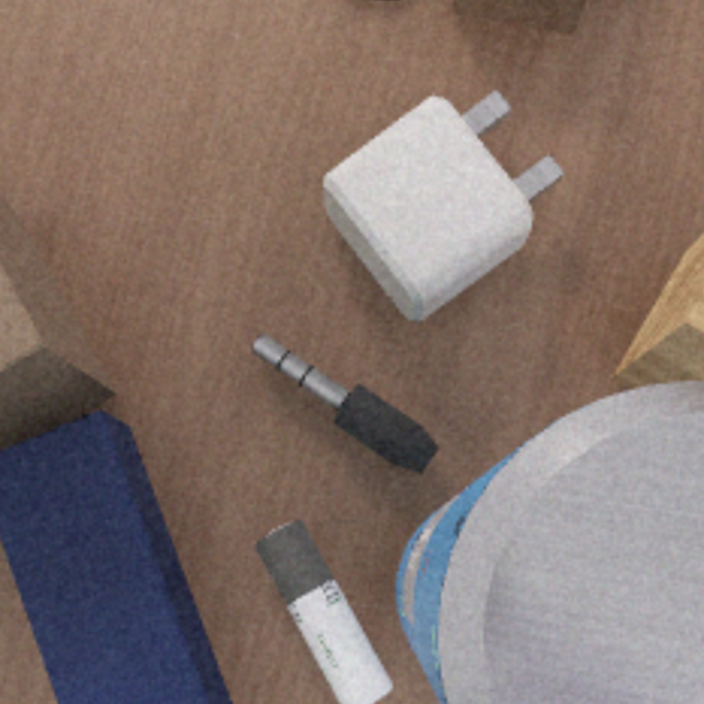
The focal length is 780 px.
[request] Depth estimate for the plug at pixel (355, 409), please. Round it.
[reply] approx. 8 inches
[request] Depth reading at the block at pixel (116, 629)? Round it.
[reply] approx. 7 inches
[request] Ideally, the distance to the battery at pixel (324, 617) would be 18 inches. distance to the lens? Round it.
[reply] approx. 7 inches
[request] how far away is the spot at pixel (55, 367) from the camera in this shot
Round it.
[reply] approx. 7 inches
